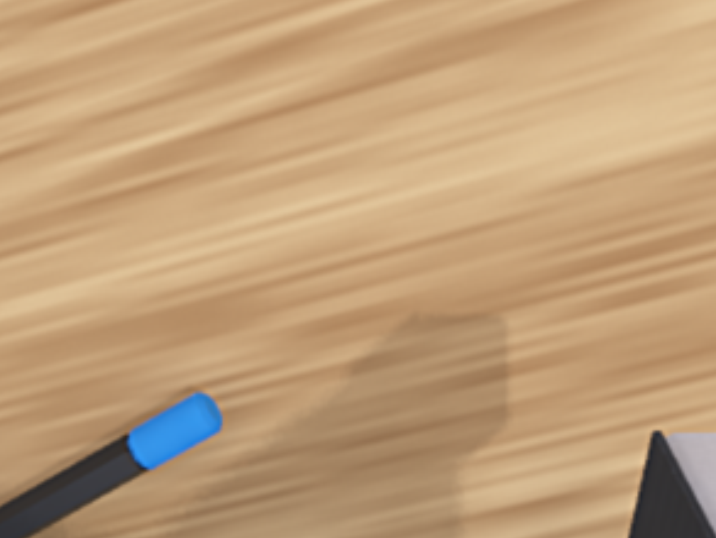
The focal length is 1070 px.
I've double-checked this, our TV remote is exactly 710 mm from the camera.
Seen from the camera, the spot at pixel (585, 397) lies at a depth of 174 mm.
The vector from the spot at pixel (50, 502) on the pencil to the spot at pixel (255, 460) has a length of 34 mm.
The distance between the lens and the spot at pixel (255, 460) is 177 mm.
